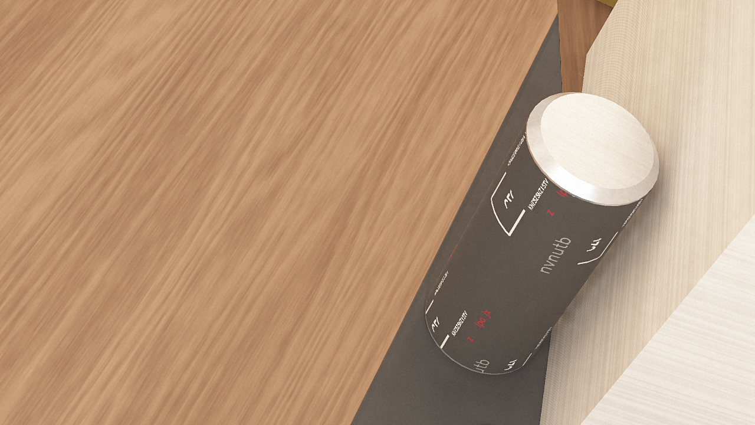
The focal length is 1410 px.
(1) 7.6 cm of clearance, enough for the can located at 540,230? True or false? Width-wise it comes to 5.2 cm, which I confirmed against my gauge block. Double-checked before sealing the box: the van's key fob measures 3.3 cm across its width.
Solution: True
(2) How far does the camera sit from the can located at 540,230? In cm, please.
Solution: 53 cm
